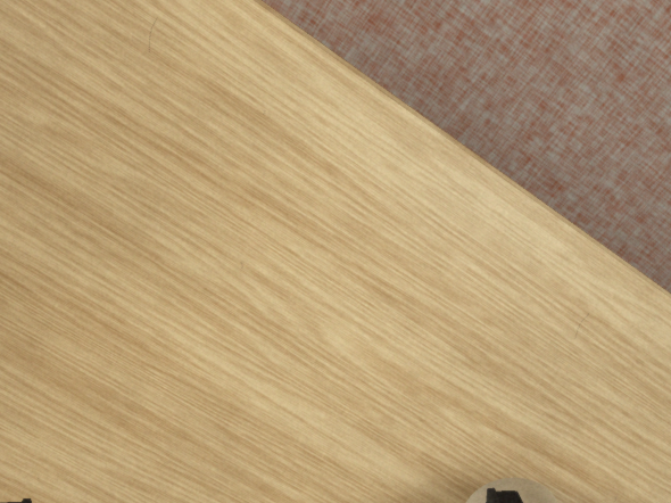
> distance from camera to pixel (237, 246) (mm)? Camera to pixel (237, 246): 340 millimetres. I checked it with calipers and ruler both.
340
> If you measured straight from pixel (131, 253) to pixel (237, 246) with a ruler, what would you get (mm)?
63
